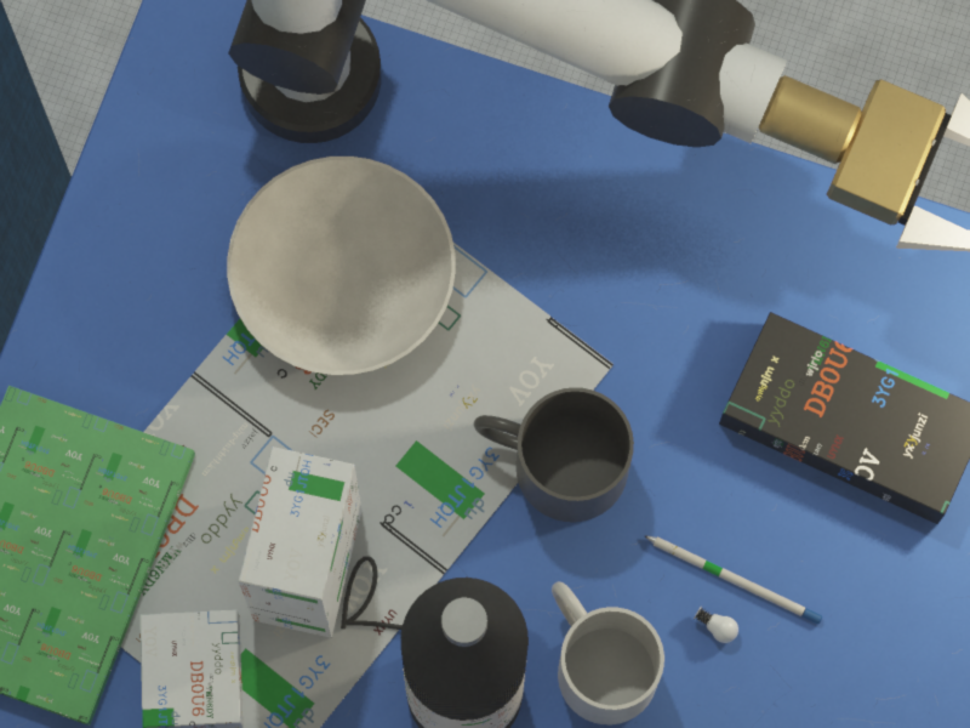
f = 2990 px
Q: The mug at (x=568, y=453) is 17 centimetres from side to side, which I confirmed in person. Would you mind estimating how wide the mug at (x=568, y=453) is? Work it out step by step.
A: True span = 17.0 cm (as stated)
Answer: 17.0 cm
